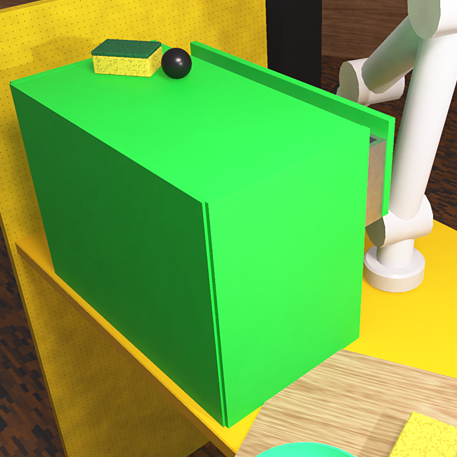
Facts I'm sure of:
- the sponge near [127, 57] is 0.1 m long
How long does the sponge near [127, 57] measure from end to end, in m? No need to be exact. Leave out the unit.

0.1

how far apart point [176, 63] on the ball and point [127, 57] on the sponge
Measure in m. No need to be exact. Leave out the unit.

0.08

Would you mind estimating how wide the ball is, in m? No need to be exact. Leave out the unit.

0.04

